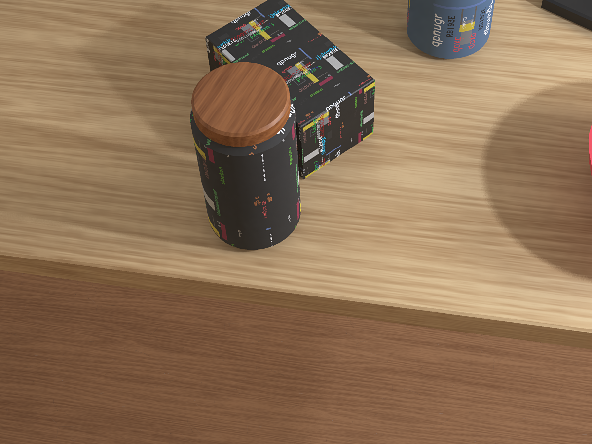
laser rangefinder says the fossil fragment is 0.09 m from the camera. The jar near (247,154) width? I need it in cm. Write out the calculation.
Distance from the camera ≈ 79.9 cm
Edge pixels: (198, 164), (297, 147)
Apparent size = sqrt((297 - 198)^2 + (164 - 147)^2) = 100 px
Focal length ≈ 1060 px
Physical size = distance from the camera * apparent size / focal length = 79.9 * 100 / 1060 = 7.5 cm
